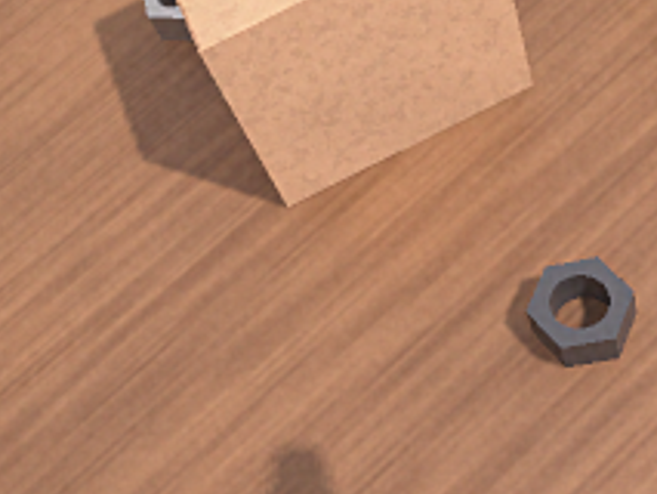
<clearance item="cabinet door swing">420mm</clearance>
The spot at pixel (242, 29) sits 243mm from the camera.
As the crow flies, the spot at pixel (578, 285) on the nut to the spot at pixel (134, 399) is 104mm.
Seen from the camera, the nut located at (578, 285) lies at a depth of 256mm.
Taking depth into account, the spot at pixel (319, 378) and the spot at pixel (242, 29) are 79mm apart.
